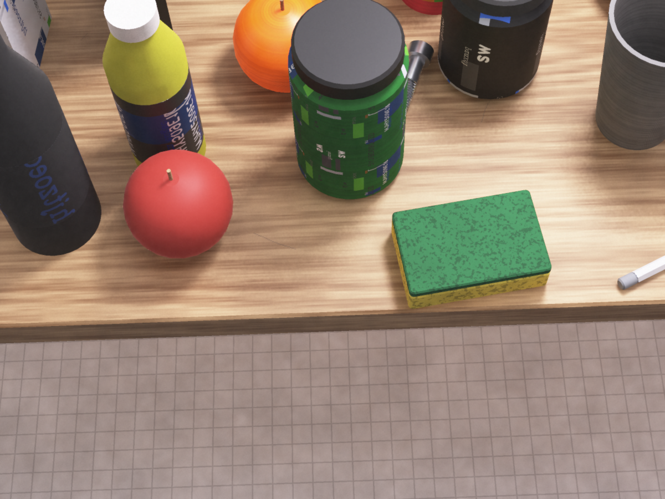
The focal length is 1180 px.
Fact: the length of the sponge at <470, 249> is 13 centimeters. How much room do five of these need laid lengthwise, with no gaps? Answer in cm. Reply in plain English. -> That would be 65 centimeters.
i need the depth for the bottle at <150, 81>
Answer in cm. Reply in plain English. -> The depth is 98 centimeters.
